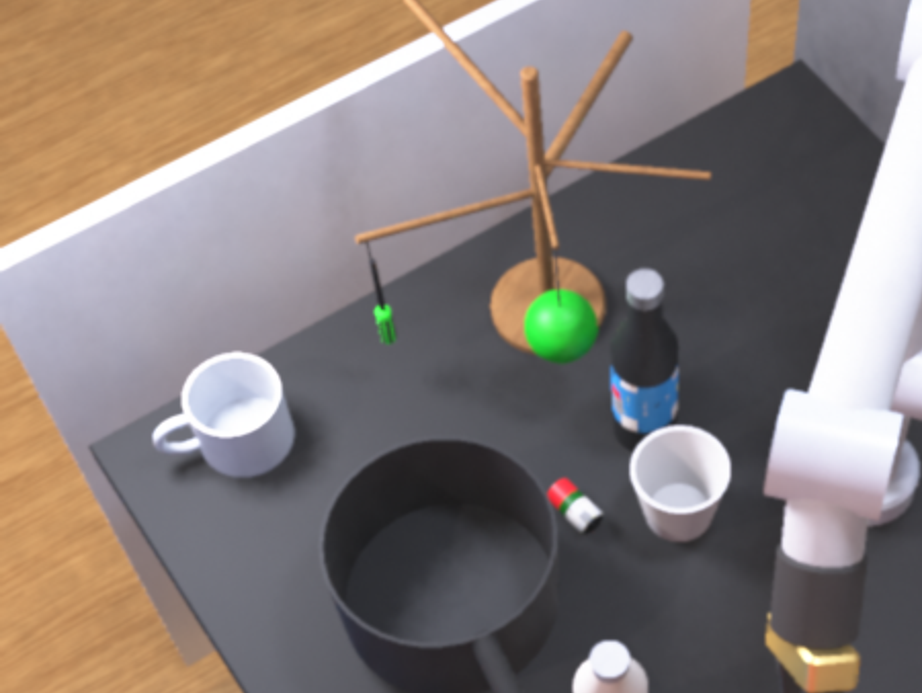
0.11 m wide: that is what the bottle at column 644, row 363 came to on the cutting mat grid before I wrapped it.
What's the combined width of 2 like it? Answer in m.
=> It works out to 0.22 m.
